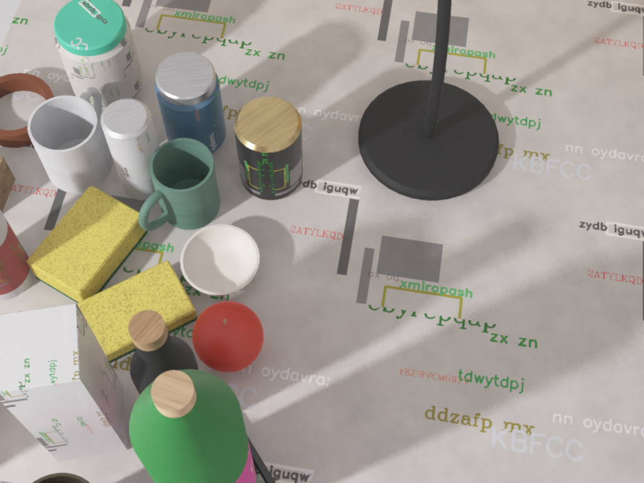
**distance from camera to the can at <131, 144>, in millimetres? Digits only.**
969

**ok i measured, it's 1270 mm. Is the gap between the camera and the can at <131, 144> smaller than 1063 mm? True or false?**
False

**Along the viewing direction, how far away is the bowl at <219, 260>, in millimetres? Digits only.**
1356

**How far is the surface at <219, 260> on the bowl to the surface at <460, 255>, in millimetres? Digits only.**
358

